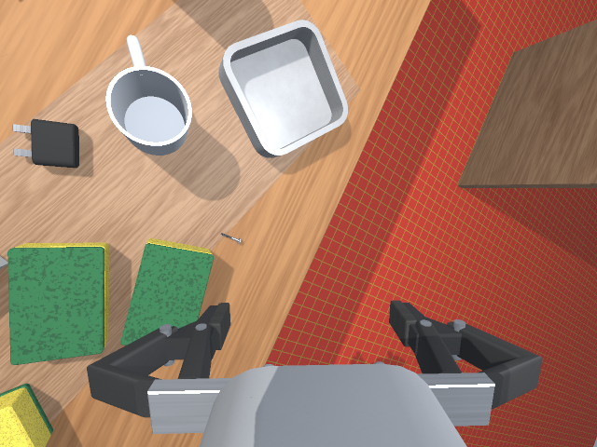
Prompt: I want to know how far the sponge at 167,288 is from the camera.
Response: 30.2 cm

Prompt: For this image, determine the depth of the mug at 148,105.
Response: 30.7 cm

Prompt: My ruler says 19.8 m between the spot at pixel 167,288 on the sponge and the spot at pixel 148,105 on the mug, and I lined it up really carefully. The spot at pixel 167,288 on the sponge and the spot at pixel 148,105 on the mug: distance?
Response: That 19.8 m doesn't fit this picture. I'd estimate 19.8 cm.

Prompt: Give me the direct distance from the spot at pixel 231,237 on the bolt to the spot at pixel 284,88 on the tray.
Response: 20.5 cm

